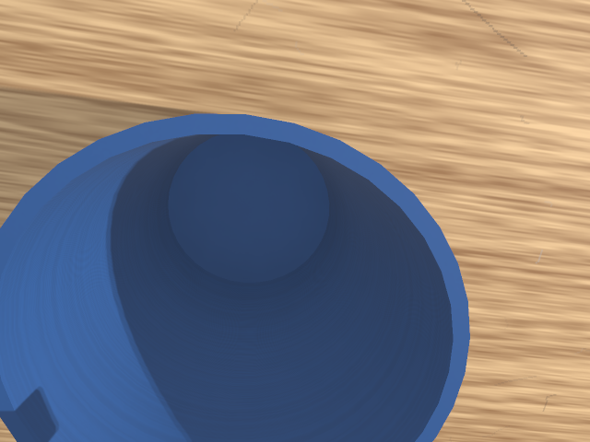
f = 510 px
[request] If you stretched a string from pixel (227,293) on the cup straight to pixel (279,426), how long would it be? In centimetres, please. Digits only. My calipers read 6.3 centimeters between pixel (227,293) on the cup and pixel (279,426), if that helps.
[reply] 6.3
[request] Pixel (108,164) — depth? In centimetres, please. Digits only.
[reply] 9.1
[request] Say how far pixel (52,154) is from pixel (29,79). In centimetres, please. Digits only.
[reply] 2.6
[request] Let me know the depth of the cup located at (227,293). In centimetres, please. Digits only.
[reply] 18.6
